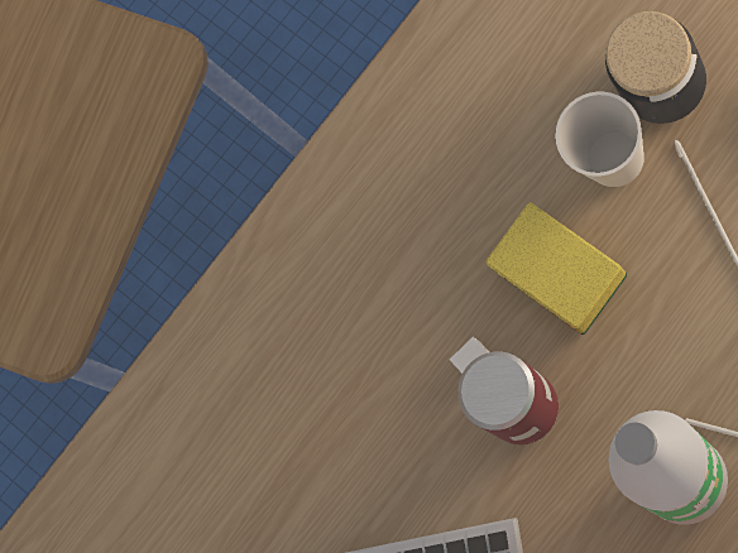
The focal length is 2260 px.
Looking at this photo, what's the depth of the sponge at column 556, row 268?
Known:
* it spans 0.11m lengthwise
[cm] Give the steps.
Actual span ≈ 11.0 cm (as stated)
Edges: (507, 232), (605, 303)
Span in the image = √((605 - 507)² + (303 - 232)²) = 121 px
Depth = focal length × actual span / span in the image = 2260 × 11.0 / 121 = 205.5 cm
